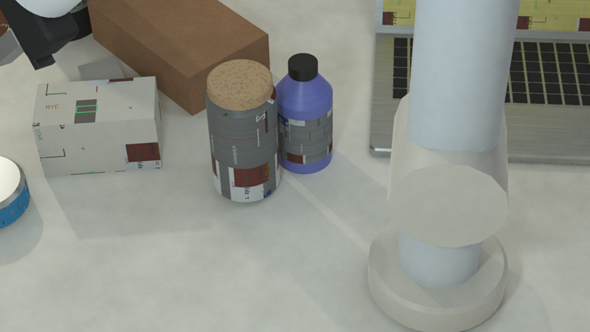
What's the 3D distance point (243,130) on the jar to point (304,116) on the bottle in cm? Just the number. 7.8
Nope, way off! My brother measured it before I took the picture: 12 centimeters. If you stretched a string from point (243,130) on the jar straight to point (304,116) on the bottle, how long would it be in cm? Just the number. 12
